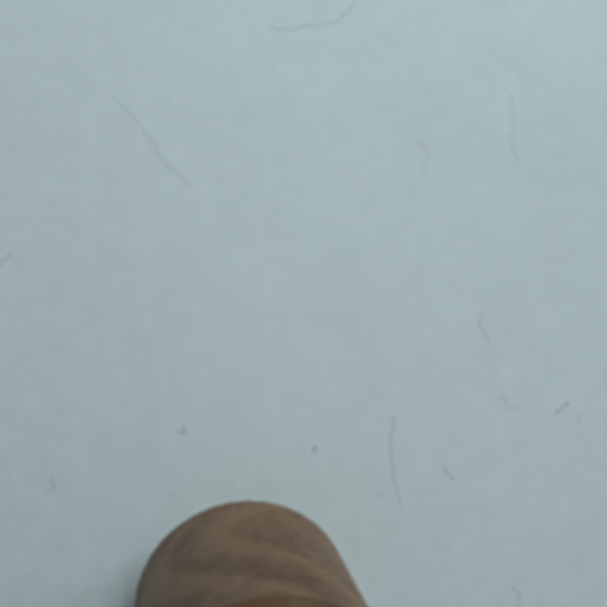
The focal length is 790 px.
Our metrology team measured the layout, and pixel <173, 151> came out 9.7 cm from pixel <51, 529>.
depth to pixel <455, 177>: 20.3 cm
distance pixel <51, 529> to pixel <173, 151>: 9.7 cm
